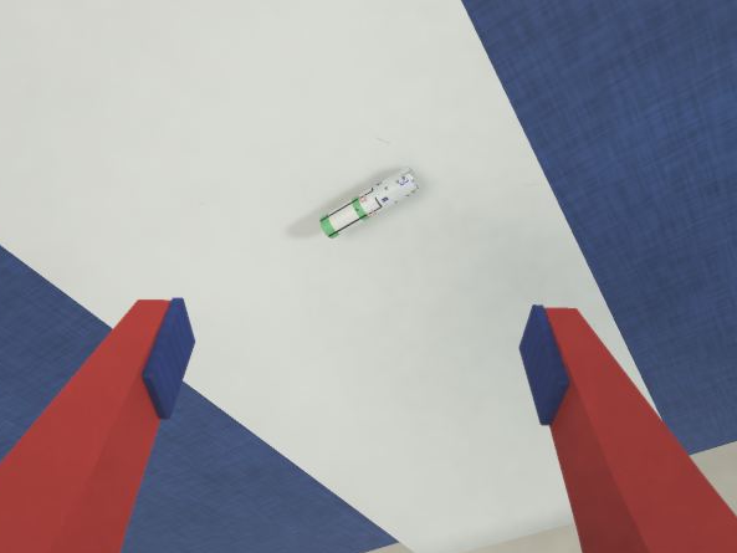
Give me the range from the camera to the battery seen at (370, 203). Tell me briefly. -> Along the camera's viewing axis, the battery seen at (370, 203) is 0.211 m out.
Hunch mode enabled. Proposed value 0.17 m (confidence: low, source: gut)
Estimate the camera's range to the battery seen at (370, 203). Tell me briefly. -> The range from the camera to the battery seen at (370, 203) is 0.211 m.
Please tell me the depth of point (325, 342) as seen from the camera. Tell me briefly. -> In camera coordinates, point (325, 342) has a depth of 0.279 m.
